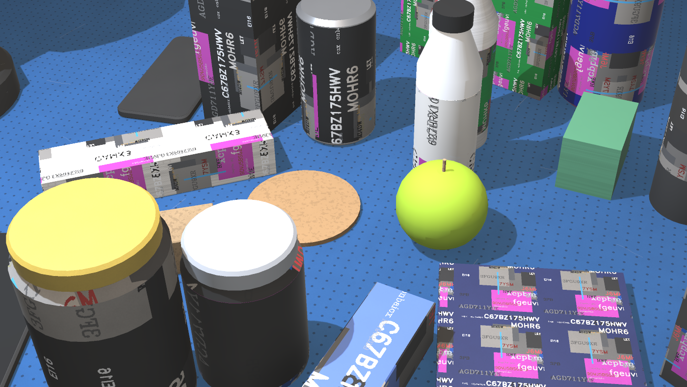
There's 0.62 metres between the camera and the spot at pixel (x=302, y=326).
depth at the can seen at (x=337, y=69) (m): 0.82
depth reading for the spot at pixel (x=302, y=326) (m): 0.62
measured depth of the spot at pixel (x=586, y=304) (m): 0.68
